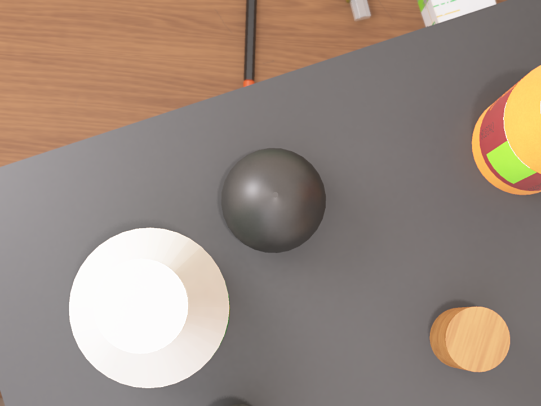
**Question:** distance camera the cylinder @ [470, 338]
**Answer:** 0.448 m.

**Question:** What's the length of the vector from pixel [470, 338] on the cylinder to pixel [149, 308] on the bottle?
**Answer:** 0.146 m.

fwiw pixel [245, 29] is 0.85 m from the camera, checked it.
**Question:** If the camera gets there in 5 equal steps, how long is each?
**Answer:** 0.17 m.

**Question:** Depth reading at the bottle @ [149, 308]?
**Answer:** 0.361 m.

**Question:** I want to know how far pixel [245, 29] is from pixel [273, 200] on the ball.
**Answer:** 0.426 m.

